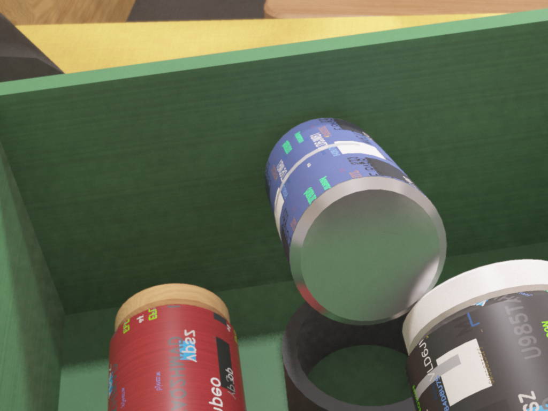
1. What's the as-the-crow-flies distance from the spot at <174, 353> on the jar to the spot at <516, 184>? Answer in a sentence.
Going straight from the spot at <174, 353> on the jar to the spot at <516, 184> covers 23.7 cm.
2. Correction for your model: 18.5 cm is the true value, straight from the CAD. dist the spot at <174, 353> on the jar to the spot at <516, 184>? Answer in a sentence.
Measured point to point, the spot at <174, 353> on the jar and the spot at <516, 184> are 18.5 cm apart.
